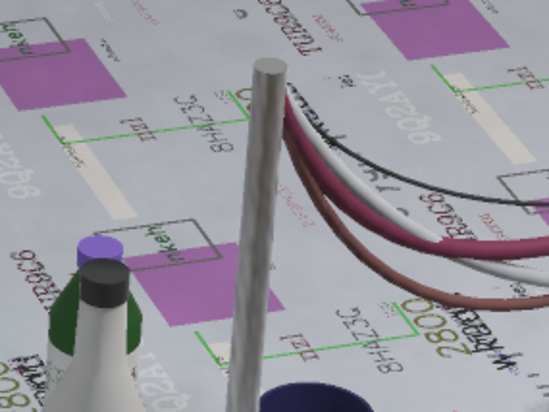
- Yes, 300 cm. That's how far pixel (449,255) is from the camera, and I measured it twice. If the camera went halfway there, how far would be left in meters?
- That would be 1.5 metres.
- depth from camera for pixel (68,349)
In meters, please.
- The camera is 3.18 metres from pixel (68,349).
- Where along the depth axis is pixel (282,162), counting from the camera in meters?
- The camera is 3.63 metres from pixel (282,162).
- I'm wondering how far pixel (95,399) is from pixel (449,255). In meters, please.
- Straight line: 0.25 metres.
